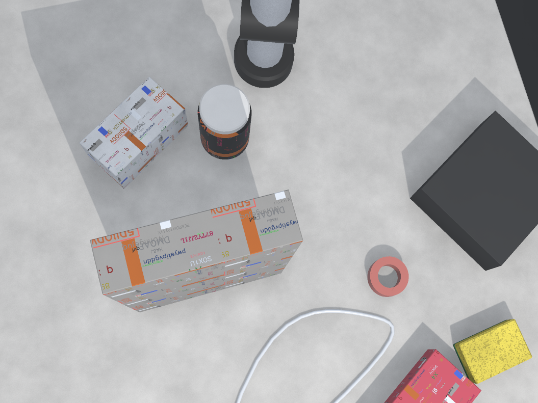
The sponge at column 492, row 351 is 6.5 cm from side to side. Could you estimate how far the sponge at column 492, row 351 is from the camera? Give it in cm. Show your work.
Real size ≈ 6.5 cm (your figure)
Edges: (483, 330), (502, 372)
Size in the image = √((502 − 483)² + (372 − 330)²) = 46 px
Focal length ≈ 710 px
Depth = focal length × real size / size in the image = 710 × 6.5 / 46 = 100.3 cm
